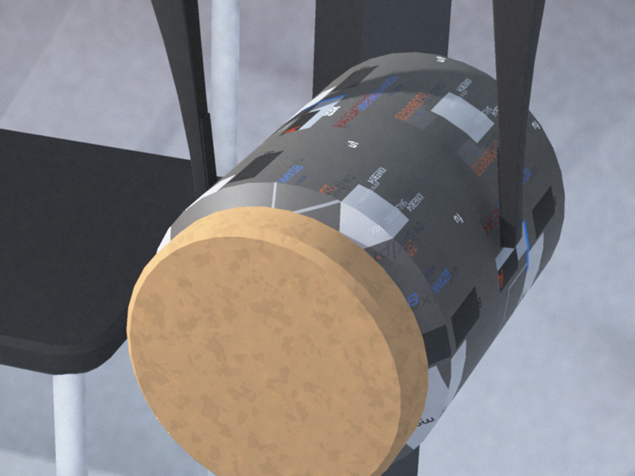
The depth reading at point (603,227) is 110 inches.
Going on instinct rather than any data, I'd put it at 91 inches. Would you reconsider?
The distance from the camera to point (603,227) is 110 inches.
